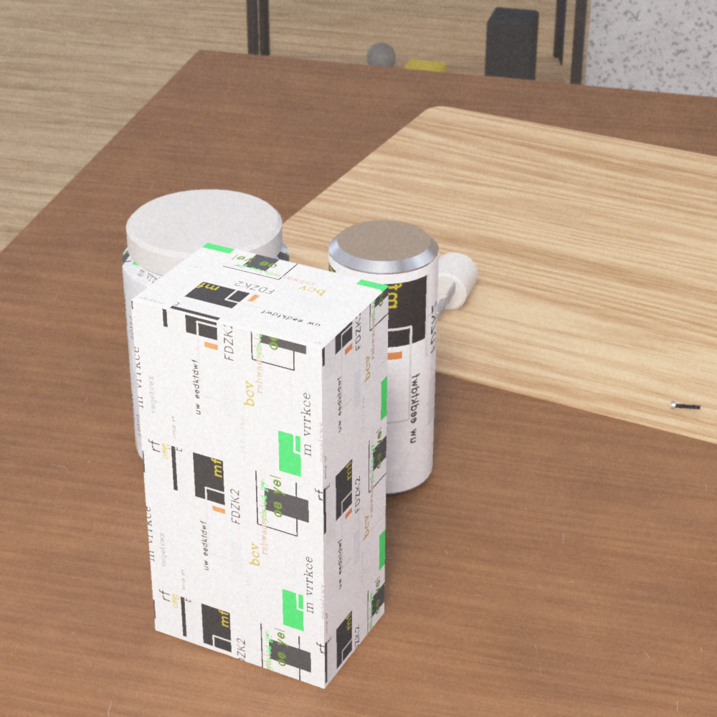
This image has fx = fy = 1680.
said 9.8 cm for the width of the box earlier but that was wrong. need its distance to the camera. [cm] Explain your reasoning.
Physical span ≈ 10.4 cm
Edges: (143, 464), (385, 467)
Span in the image = √((385 - 143)² + (467 - 464)²) = 242 px
Distance from the camera = focal length × physical span / span in the image = 1680 × 10.4 / 242 = 72.2 cm
